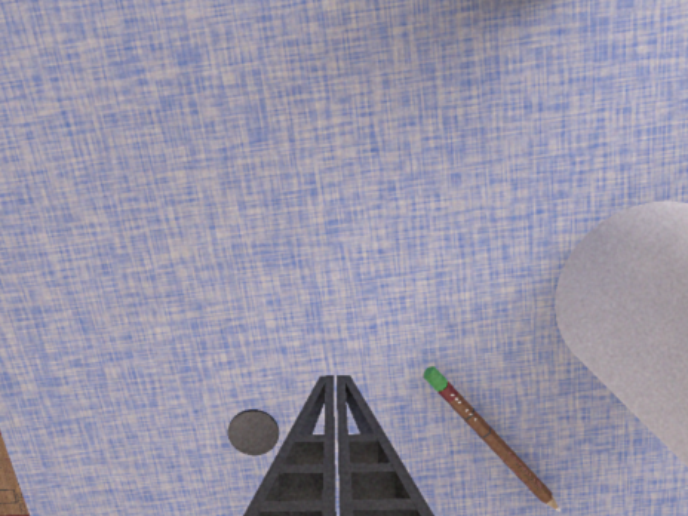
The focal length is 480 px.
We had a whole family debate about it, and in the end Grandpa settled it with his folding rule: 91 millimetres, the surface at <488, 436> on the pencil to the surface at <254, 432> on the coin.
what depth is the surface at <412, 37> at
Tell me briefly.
Depth: 153 millimetres.

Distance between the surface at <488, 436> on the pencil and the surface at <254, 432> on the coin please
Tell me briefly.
According to the information above, 91 millimetres.

